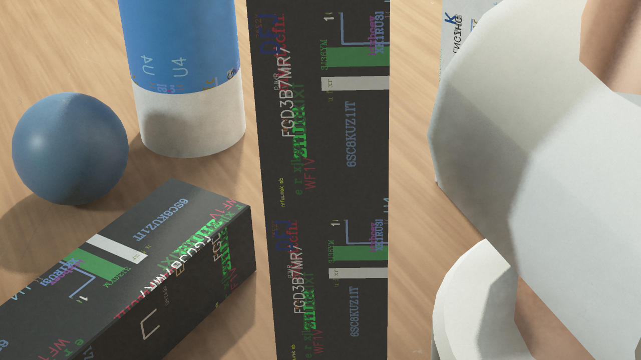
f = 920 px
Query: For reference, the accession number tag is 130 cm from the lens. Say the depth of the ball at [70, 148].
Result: 43.6 cm.
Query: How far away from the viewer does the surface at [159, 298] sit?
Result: 36.5 cm.
